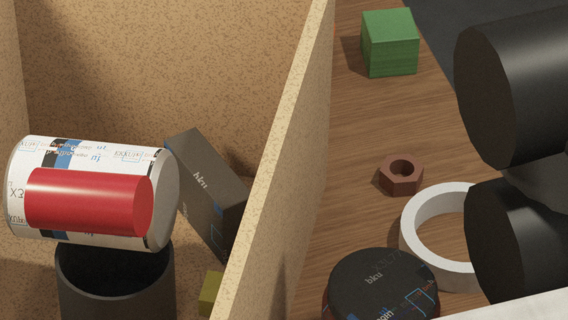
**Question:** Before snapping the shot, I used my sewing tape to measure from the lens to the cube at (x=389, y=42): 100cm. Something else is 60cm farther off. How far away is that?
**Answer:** 160cm

